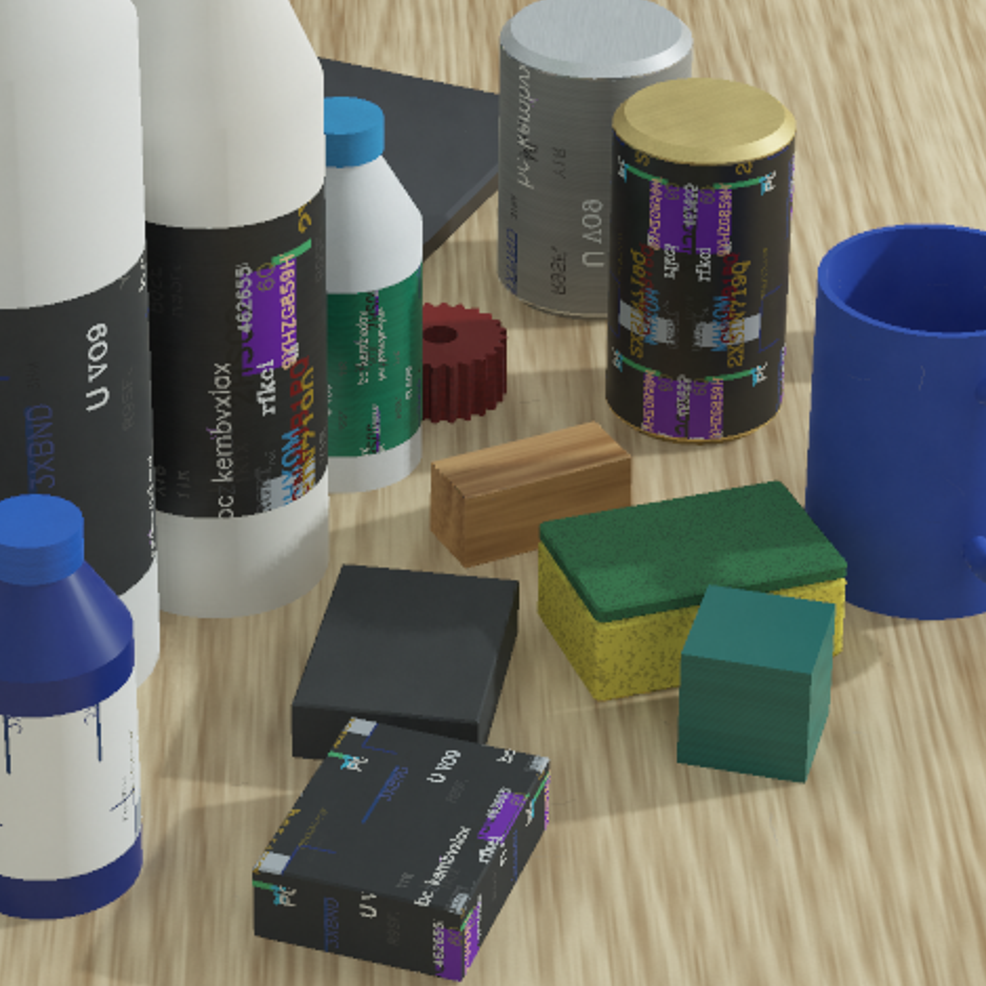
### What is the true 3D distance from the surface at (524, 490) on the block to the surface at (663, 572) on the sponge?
3.3 in.

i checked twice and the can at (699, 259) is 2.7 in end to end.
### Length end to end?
2.7 in.

